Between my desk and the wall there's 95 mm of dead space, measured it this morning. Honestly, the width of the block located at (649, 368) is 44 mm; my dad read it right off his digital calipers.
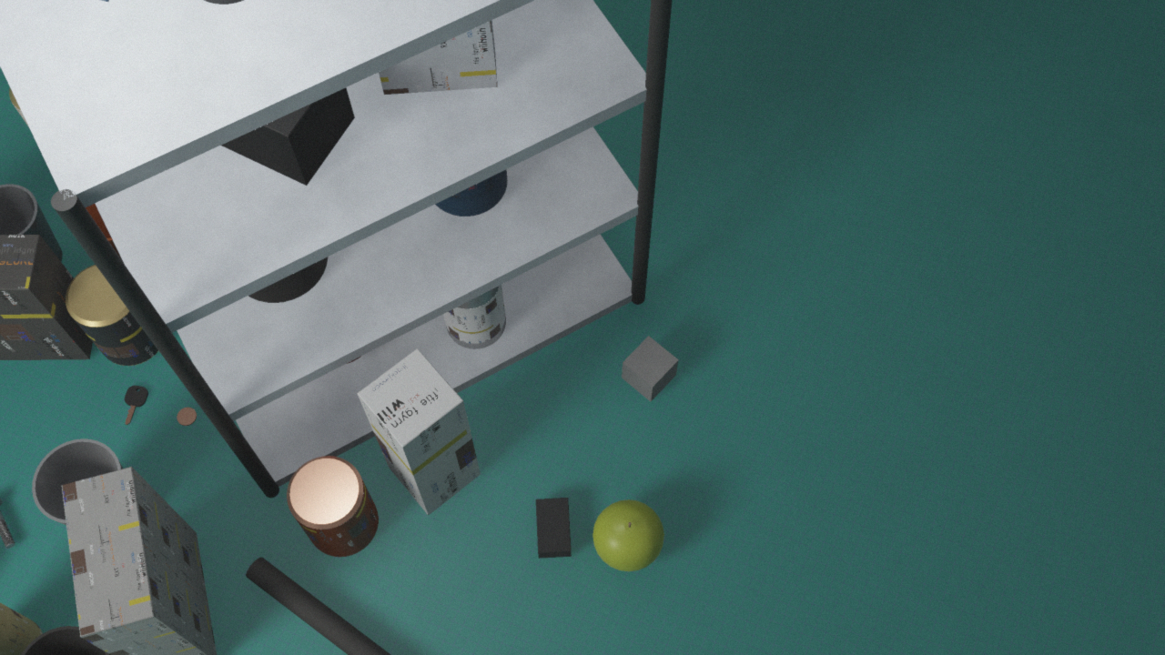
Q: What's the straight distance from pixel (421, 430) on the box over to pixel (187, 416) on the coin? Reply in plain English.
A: Straight-line distance, pixel (421, 430) on the box to pixel (187, 416) on the coin: 326 mm.
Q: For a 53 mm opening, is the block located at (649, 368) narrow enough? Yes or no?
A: Yes.
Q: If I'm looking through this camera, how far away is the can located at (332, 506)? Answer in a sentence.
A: The range from the camera to the can located at (332, 506) is 1119 mm.
